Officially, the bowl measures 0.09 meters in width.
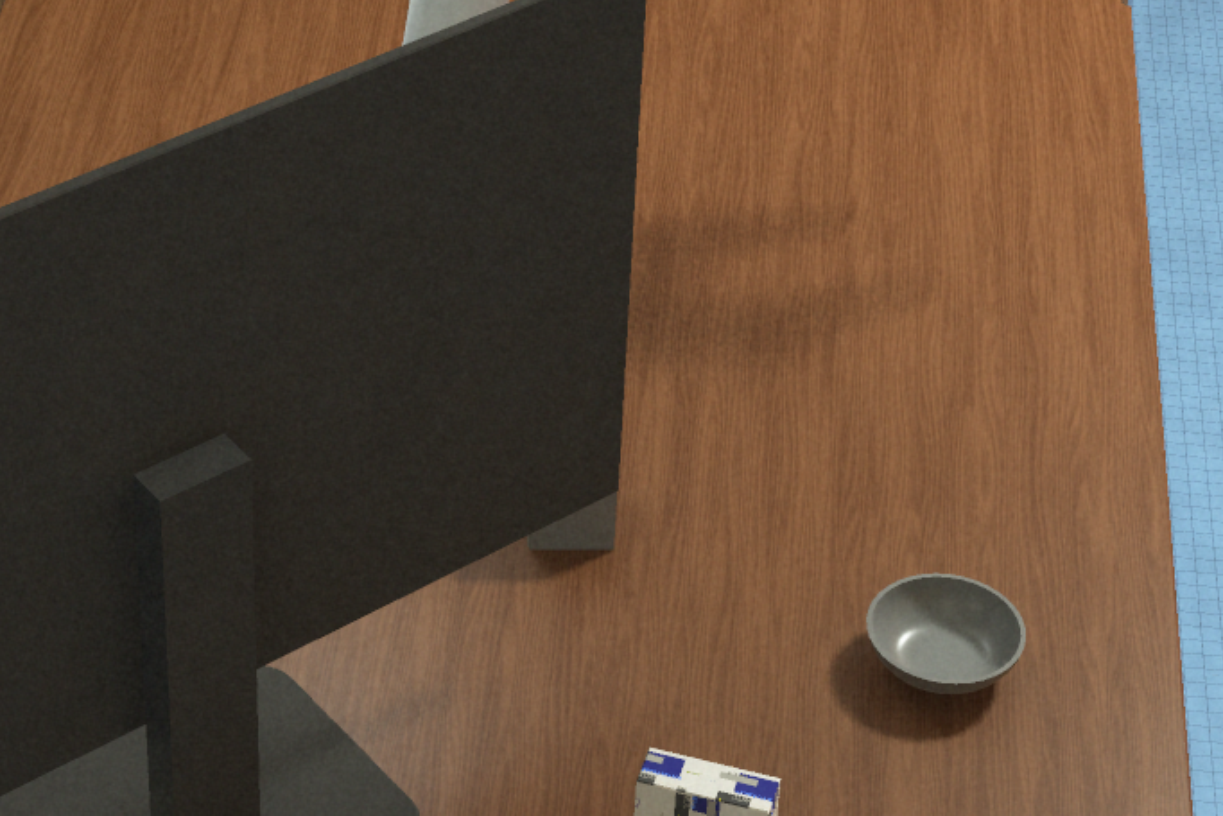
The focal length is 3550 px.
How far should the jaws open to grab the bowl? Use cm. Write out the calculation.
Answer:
Actual size = 9.0 cm (as stated)
No estimate is needed, so the answer is 9.0 cm.
